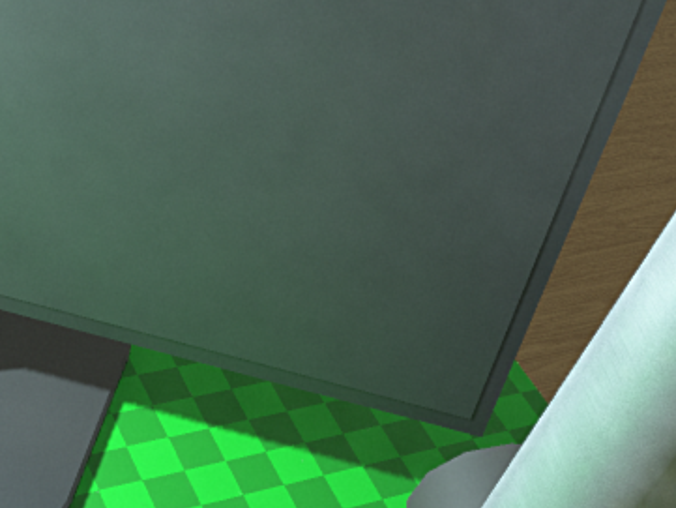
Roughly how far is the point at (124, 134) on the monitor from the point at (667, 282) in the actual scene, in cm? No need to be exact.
27 centimeters
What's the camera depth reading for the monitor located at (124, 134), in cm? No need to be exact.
61 centimeters
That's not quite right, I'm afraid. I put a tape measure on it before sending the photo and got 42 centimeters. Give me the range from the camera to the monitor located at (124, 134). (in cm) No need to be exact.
42 centimeters
